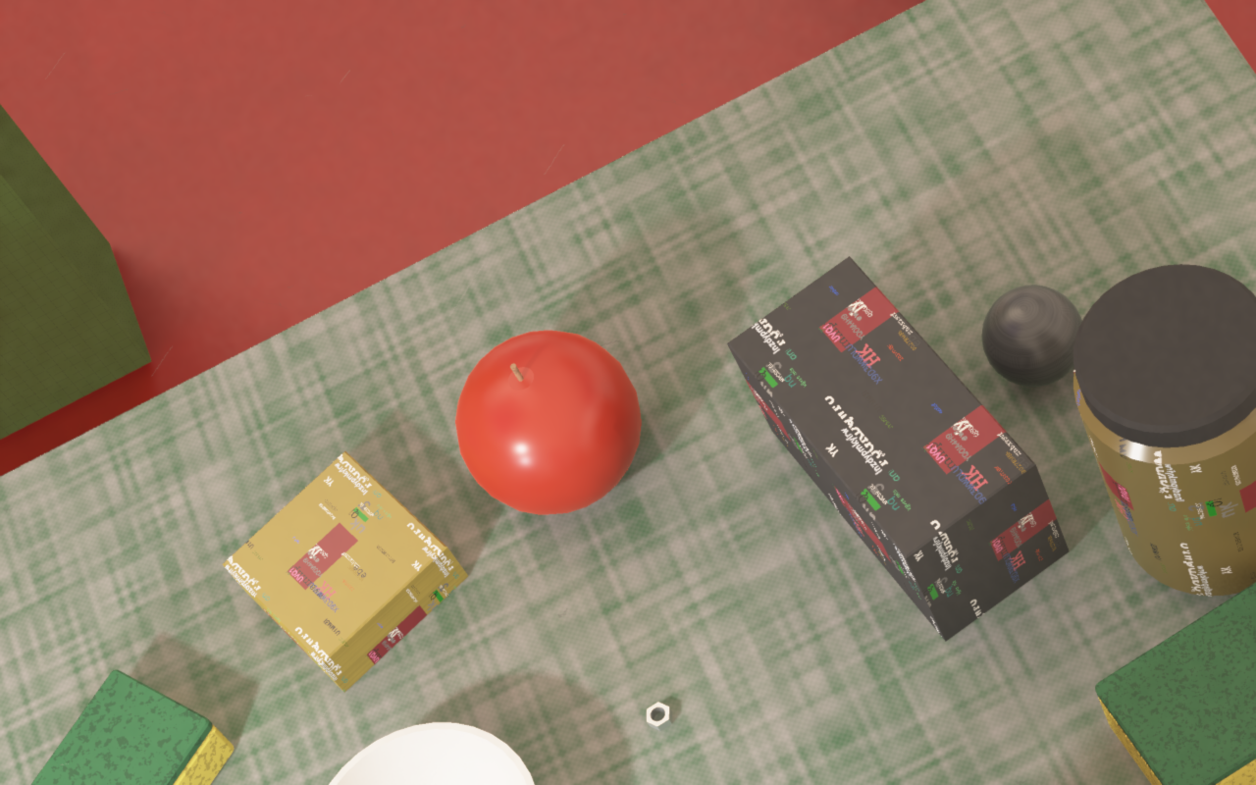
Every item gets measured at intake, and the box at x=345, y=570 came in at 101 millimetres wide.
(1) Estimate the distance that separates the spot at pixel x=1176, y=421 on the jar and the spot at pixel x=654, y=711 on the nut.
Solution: Approx. 371 millimetres.
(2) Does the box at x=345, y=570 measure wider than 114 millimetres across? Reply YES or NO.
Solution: NO.
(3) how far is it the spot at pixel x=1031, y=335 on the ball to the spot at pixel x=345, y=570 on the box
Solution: Approx. 423 millimetres.
